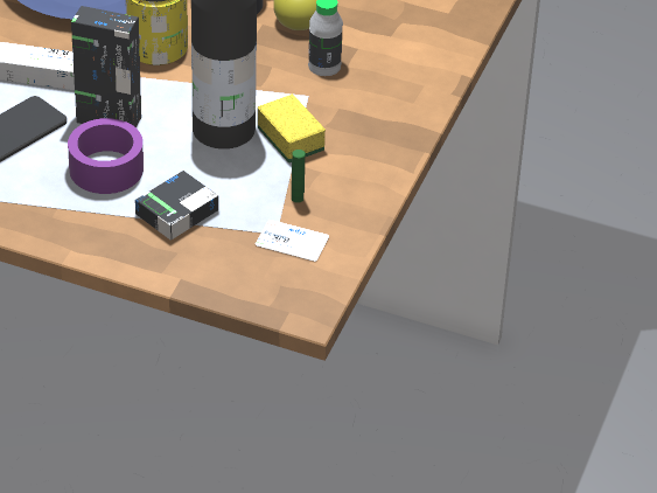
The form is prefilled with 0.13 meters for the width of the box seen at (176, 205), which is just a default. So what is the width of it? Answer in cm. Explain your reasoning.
Depth: about 297.5 cm
Edges: (148, 222), (205, 187)
Span in the image = sqrt((205 - 148)^2 + (222 - 187)^2) = 67 px
Focal length: about 2240 px
Actual span = depth * span in the image / focal length = 297.5 * 67 / 2240 = 8.9 cm
